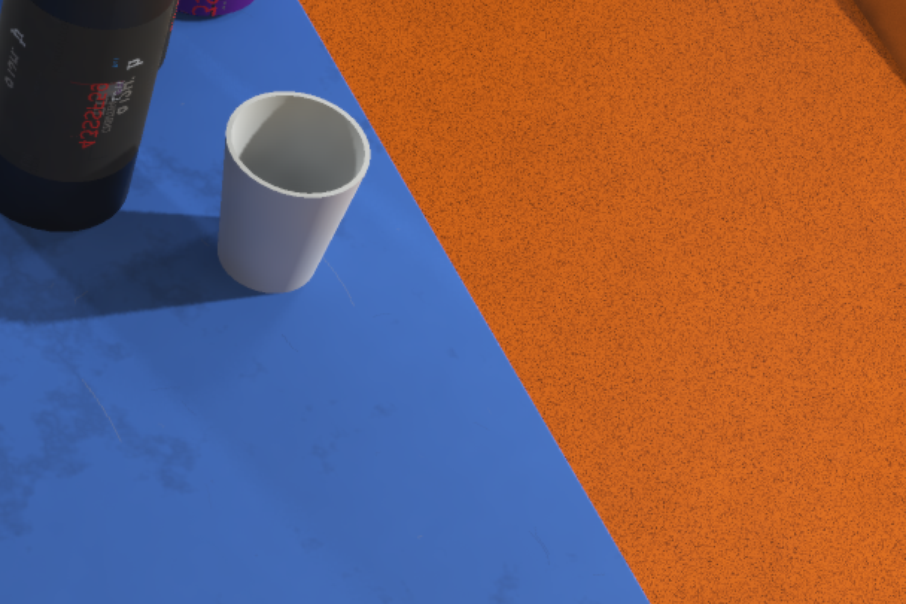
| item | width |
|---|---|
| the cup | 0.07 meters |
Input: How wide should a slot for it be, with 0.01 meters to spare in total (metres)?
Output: 0.08
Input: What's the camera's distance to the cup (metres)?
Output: 2.16
